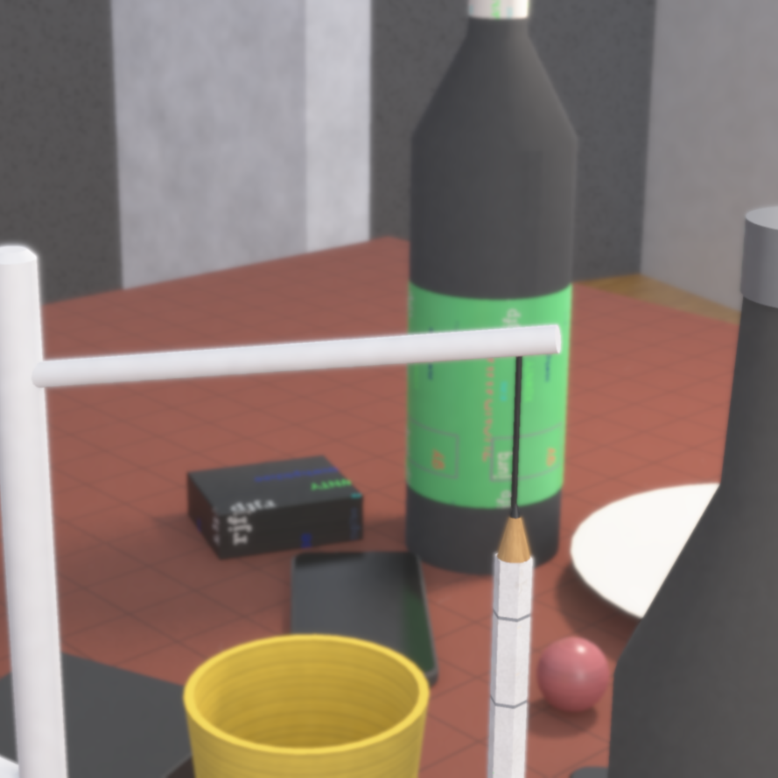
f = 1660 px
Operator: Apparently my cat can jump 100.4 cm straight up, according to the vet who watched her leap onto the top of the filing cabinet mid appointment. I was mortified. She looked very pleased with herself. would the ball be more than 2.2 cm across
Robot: yes
